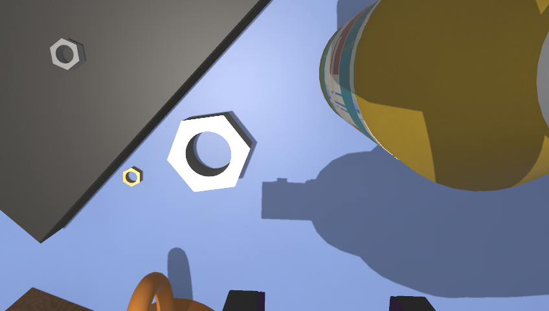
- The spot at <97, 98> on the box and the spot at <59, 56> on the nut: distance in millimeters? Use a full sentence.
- The Euclidean distance from the spot at <97, 98> on the box to the spot at <59, 56> on the nut measures 26 mm.
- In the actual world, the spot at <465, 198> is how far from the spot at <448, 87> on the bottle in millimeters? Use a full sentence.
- Between the spot at <448, 87> on the bottle and the spot at <465, 198>, the distance is 186 mm.
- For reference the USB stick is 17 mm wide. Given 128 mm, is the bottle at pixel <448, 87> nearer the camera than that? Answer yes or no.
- yes
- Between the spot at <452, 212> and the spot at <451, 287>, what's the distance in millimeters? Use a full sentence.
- From the spot at <452, 212> to the spot at <451, 287> it is 48 mm.
